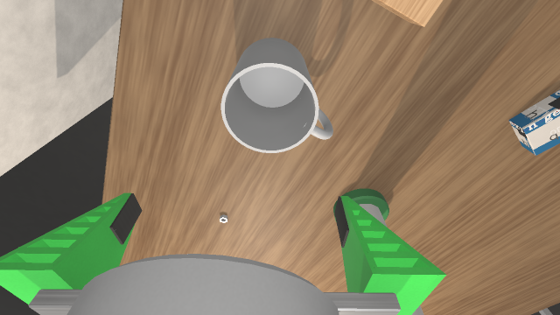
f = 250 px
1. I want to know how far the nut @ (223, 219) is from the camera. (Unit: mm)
443 mm
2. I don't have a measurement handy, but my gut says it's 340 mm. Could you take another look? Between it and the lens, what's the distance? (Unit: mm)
443 mm
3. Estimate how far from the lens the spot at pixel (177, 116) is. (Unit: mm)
327 mm
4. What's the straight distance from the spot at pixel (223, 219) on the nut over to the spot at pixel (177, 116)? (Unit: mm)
204 mm
